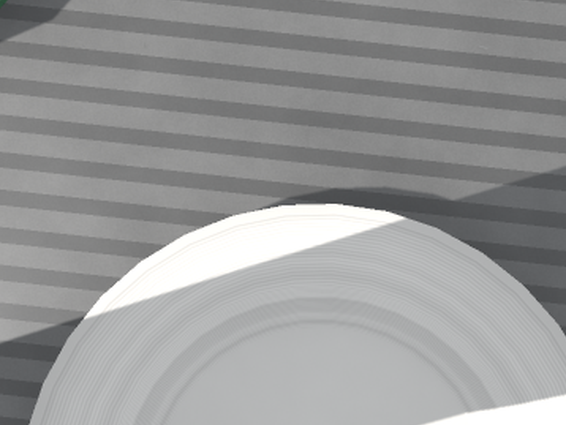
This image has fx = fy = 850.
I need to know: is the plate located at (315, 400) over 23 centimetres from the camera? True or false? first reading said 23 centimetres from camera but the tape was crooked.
true
